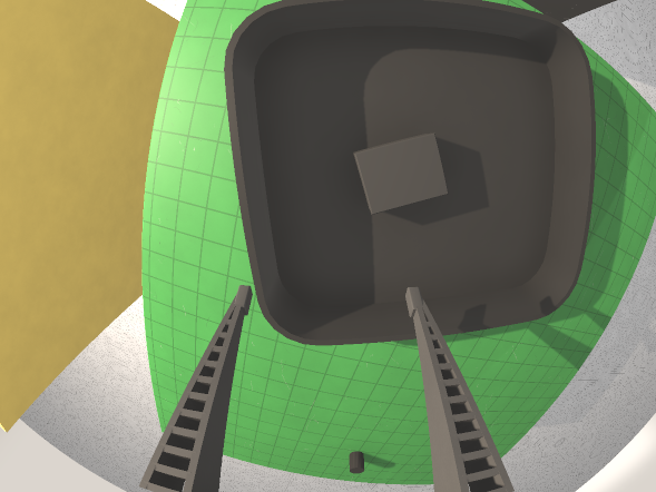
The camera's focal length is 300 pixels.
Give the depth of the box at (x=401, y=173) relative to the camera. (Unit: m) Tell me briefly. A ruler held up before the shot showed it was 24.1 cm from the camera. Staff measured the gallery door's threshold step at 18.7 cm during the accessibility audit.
0.241 meters, as you mentioned.

